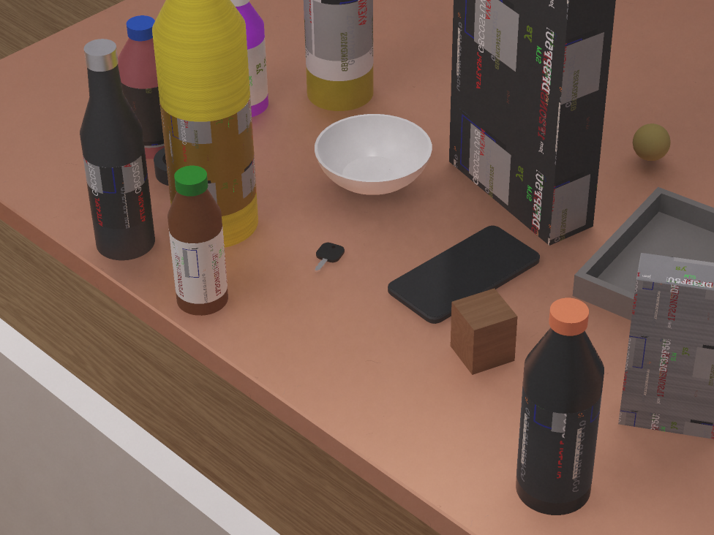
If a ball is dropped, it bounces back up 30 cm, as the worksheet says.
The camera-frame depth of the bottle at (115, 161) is 156 cm.
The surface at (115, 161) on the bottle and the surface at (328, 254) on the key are 23 cm apart.
